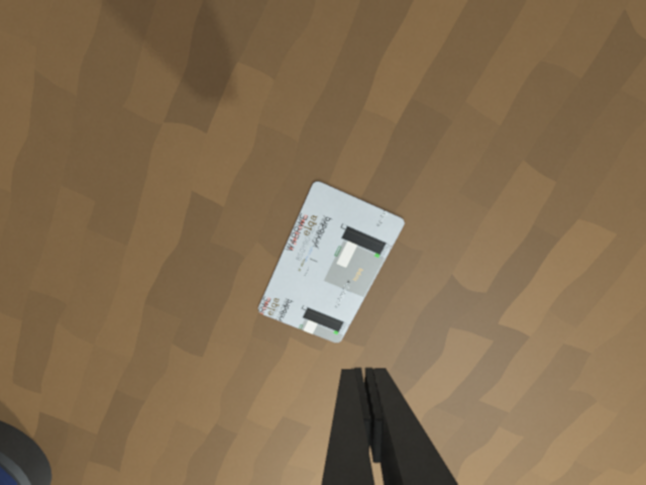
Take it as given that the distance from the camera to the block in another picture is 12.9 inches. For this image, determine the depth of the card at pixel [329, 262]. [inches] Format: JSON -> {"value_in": 8.2}
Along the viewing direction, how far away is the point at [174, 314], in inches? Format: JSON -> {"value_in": 8.7}
